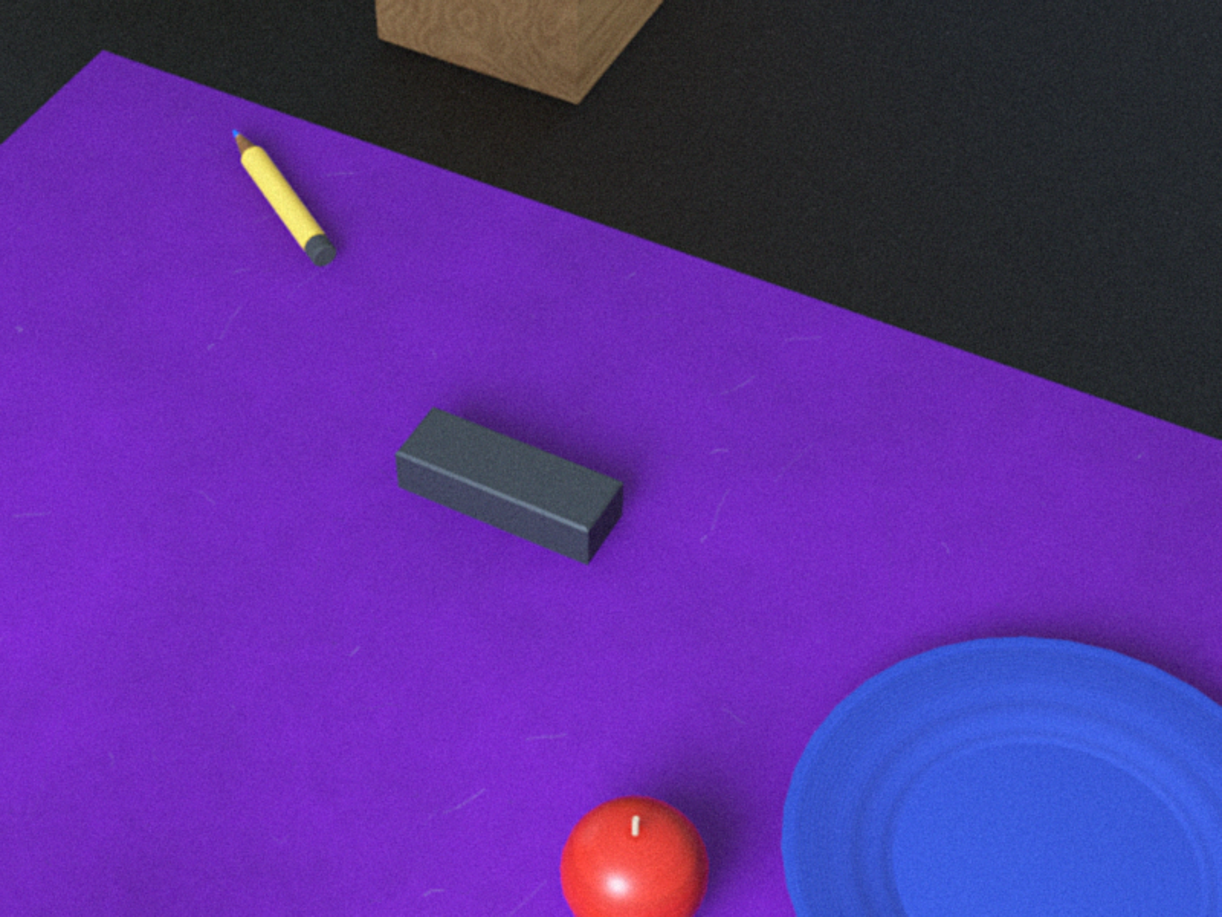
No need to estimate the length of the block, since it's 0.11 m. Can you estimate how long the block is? 0.11 m
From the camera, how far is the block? 1.072 m
